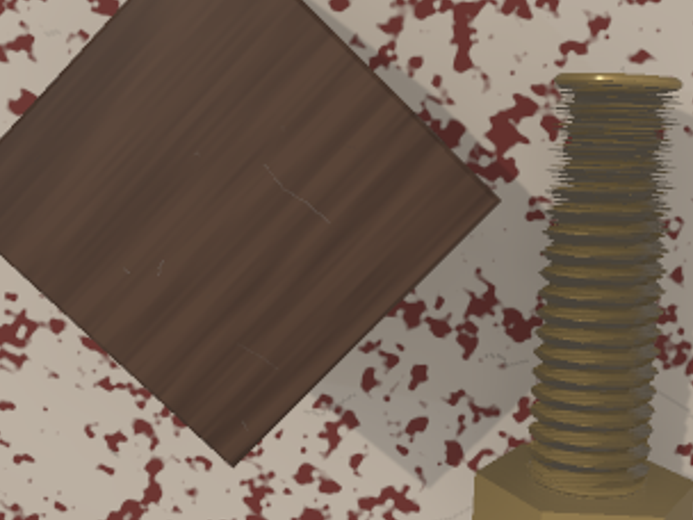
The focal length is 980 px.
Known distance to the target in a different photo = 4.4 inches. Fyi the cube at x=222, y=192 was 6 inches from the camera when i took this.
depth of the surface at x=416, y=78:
8 inches.
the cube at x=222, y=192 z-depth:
6 inches.
